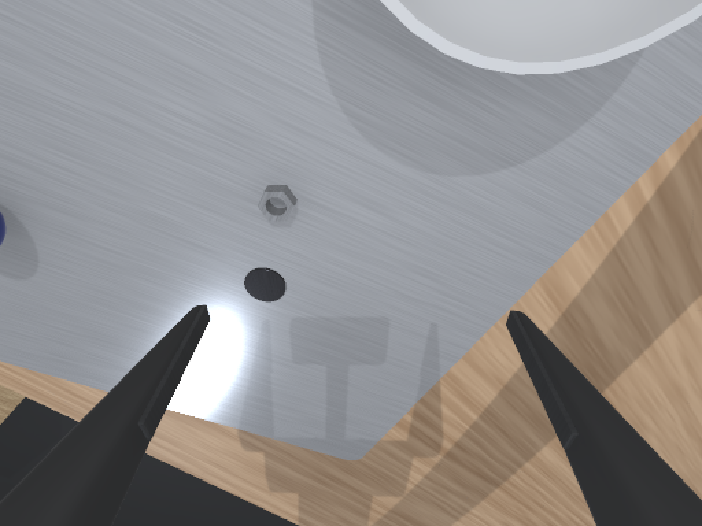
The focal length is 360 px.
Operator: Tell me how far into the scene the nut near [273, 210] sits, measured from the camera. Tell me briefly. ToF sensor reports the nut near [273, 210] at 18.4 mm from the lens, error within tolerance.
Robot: It looks closer to 18.4 centimeters, so I'd double-check that 18.4 mm.
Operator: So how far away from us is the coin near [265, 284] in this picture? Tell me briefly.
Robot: That's 21.4 centimeters.
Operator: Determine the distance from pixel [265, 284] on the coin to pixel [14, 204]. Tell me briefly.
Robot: It's about 13.8 centimeters.
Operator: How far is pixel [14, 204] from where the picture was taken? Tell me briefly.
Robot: 19.3 centimeters from the camera.
